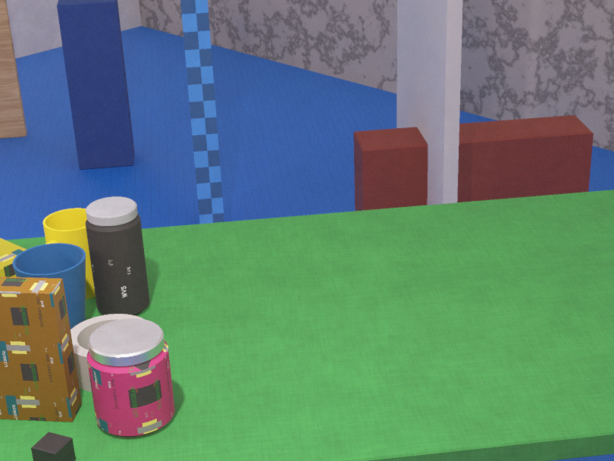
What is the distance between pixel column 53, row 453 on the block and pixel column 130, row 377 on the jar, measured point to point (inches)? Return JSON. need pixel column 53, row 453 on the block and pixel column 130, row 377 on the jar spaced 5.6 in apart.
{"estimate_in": 4.3}
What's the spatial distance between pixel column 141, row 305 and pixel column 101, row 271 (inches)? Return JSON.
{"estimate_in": 2.8}
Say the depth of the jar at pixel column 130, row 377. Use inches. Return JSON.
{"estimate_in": 46.5}
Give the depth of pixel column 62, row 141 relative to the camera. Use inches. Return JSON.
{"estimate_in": 152.6}
